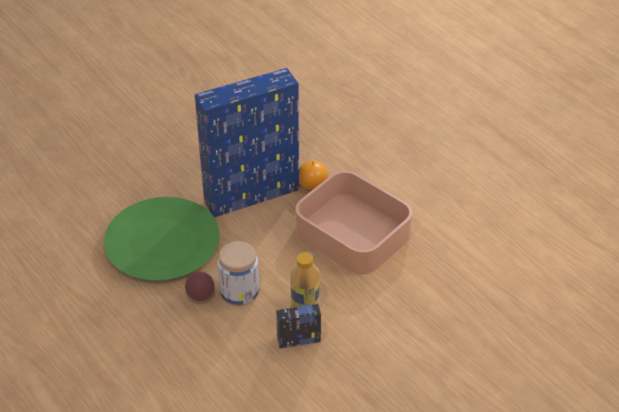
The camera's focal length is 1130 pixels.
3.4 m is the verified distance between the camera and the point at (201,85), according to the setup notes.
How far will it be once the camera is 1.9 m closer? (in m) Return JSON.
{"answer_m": 1.5}

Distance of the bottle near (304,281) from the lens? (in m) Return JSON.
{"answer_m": 2.67}

